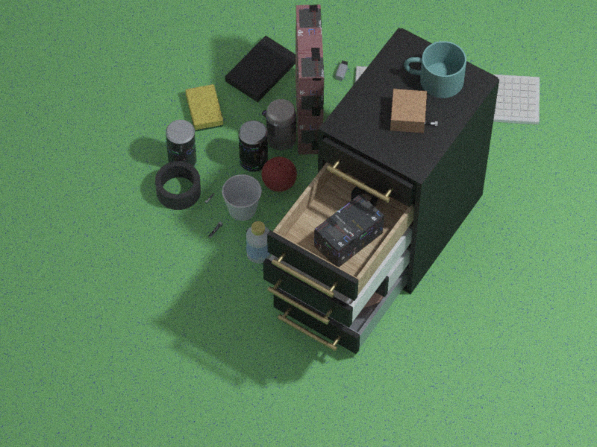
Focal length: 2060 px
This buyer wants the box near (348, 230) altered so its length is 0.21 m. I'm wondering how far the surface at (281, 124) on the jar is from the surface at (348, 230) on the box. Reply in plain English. Roughly 0.52 m in a straight line.
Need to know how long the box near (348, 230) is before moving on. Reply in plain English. Around 0.15 m, longest side.
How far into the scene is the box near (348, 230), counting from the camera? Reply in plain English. Its depth is about 4.25 m.
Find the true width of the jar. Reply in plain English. 0.07 m or so.
